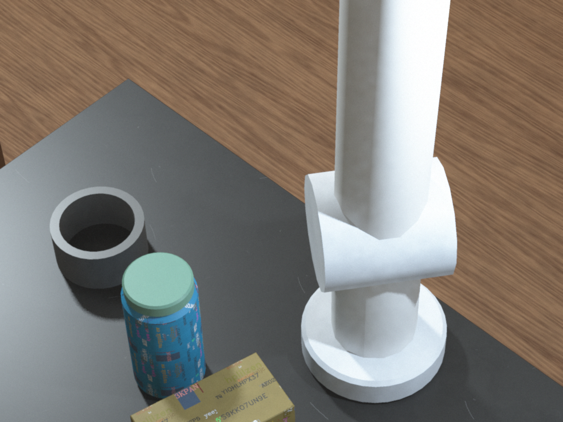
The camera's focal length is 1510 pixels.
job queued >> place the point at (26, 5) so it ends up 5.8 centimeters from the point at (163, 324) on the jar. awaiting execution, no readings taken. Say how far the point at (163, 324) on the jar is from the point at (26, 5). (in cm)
197.9
